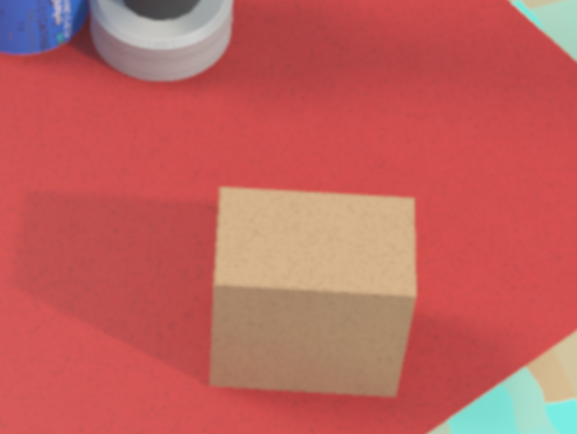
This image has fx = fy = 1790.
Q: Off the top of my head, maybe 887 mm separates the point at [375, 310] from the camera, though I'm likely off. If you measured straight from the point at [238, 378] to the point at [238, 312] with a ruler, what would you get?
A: 60 mm
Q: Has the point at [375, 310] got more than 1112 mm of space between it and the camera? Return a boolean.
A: false
